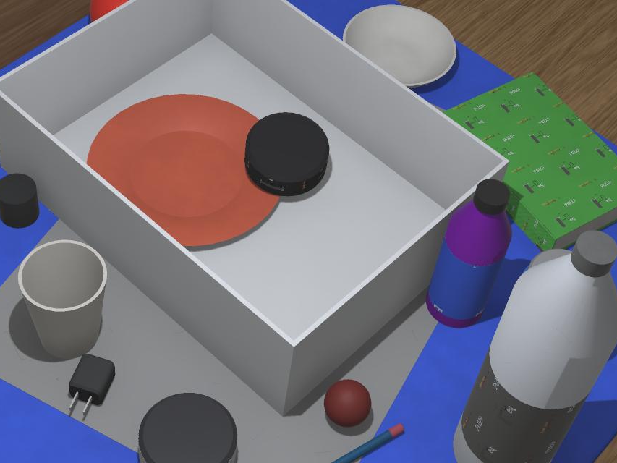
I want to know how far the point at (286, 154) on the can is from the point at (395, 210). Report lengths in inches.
That's roughly 5.1 inches.
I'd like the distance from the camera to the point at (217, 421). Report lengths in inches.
It's about 41.6 inches away.
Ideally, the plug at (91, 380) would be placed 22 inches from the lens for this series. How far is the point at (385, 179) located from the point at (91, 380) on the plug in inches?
About 15.3 inches.
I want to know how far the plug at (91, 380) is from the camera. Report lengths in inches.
42.5 inches or so.
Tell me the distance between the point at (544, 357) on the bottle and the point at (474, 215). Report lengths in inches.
Roughly 8 inches.
